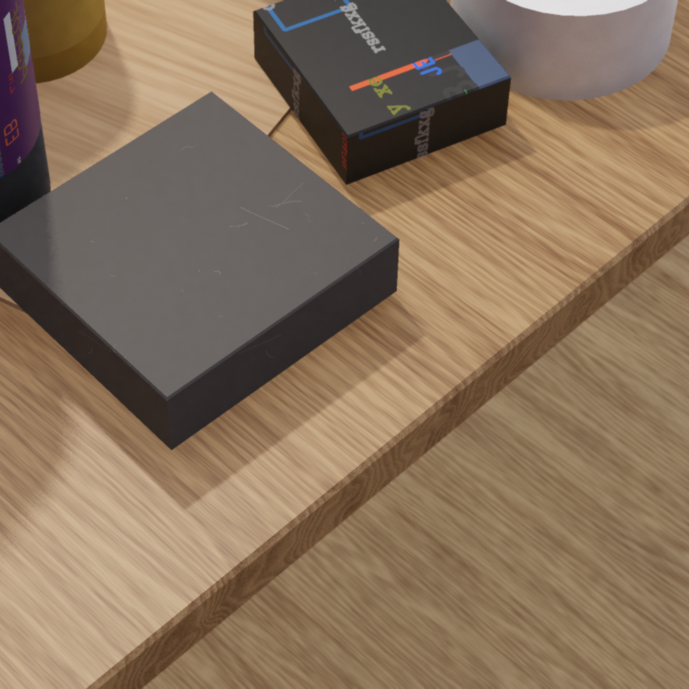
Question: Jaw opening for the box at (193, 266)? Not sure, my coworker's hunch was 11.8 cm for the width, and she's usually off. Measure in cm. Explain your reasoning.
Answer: Depth ≈ 75.9 cm
Edge pixels: (66, 349), (315, 173)
Size in pixels = √((315 − 66)² + (349 − 173)²) = 305 px
Focal length ≈ 1950 px
True size = depth × size in pixels ÷ focal length = 75.9 × 305 ÷ 1950 = 11.9 cm
